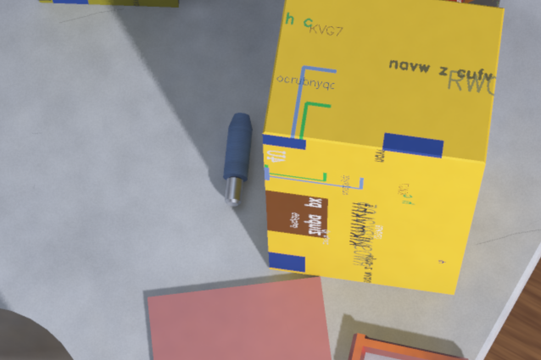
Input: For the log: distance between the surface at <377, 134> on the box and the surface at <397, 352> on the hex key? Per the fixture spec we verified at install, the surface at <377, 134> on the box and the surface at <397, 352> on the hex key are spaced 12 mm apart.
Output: Roughly 182 mm. The 12 mm figure must have the wrong number or unit.
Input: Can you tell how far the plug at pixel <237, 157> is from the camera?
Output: 999 mm
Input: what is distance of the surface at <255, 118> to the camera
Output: 1020 mm
